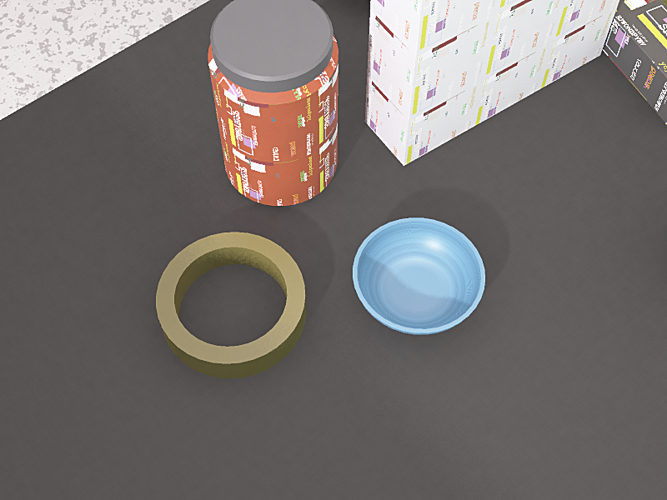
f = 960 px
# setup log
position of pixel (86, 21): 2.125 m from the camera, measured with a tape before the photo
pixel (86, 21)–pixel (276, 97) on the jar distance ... 1.5 m.
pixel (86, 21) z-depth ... 2.125 m.
